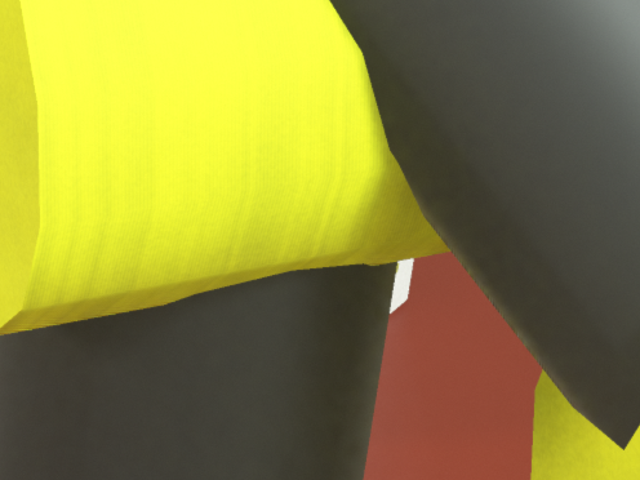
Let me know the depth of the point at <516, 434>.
80.4 centimeters.
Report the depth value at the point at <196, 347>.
58.6 centimeters.
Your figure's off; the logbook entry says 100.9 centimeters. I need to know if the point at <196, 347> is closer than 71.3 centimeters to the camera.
No.
